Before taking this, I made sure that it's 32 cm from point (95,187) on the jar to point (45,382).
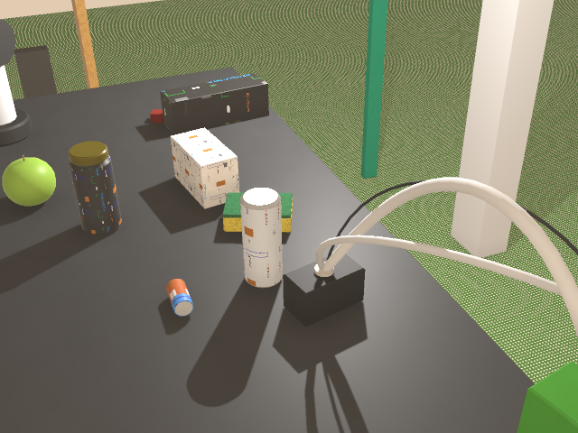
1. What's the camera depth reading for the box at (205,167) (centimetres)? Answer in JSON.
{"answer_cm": 110}
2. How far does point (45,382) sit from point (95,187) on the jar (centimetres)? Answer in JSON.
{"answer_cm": 32}
